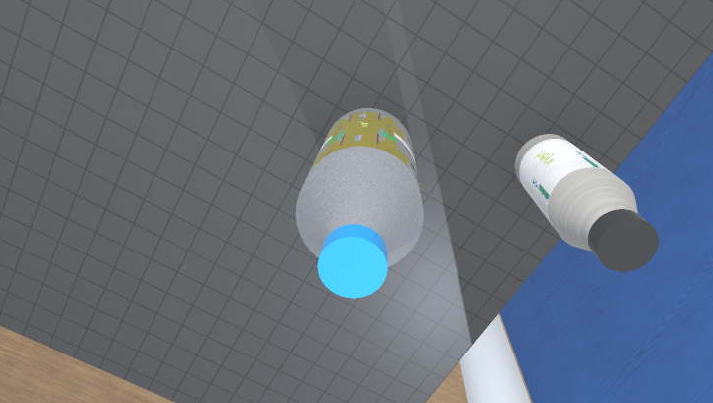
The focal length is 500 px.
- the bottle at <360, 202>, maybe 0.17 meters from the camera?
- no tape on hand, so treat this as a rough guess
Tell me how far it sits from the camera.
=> I'd say 0.233 meters.
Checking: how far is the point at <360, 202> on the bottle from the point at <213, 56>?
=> Estimated: 0.198 meters.
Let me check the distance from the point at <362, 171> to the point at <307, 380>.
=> Roughly 0.292 meters in a straight line.
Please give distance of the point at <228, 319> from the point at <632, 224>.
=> About 0.338 meters.
